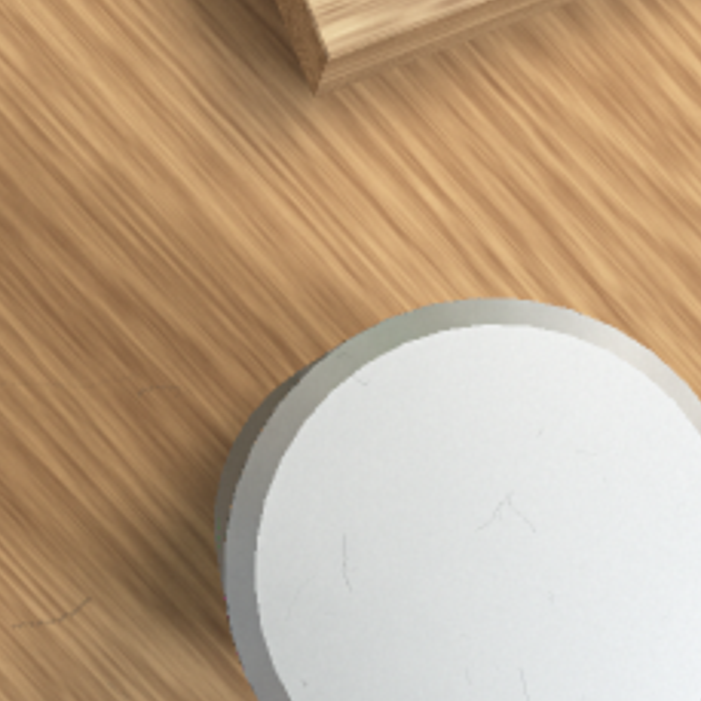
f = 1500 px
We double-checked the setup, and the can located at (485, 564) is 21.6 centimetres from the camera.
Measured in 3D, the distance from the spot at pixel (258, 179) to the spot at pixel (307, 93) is 2.2 centimetres.
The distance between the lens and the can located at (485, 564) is 21.6 centimetres.
